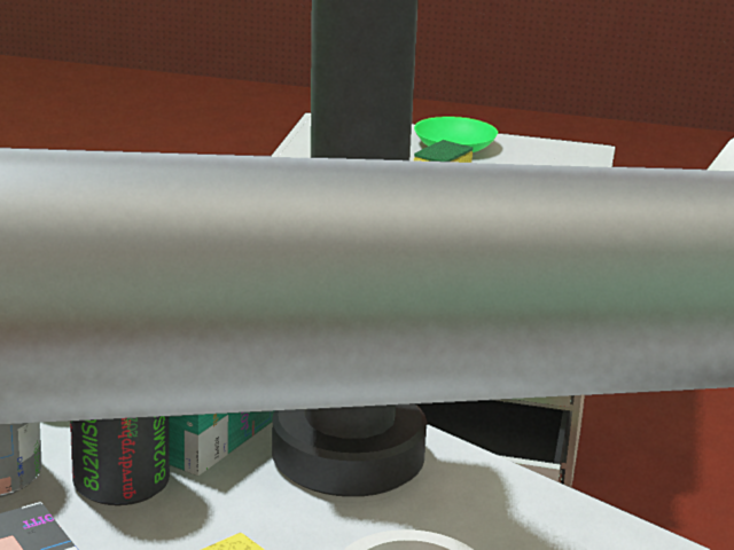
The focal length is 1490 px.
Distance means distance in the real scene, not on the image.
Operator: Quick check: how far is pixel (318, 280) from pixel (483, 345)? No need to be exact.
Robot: 0.06 m
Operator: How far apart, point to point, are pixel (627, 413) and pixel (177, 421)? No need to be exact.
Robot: 1.83 m
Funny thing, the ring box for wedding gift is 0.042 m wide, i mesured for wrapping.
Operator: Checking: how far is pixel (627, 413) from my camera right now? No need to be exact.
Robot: 2.74 m
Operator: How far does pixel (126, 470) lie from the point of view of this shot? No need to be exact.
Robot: 0.98 m
